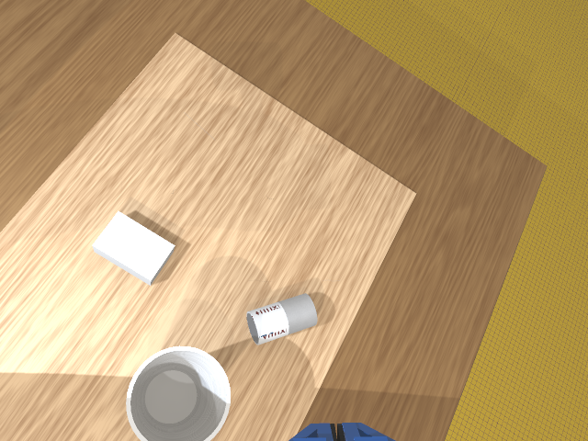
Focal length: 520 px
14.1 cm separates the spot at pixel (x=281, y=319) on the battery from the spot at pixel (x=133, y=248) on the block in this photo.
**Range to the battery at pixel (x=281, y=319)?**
~45.5 cm.

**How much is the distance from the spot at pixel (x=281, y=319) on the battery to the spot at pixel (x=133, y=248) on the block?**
14.1 cm.

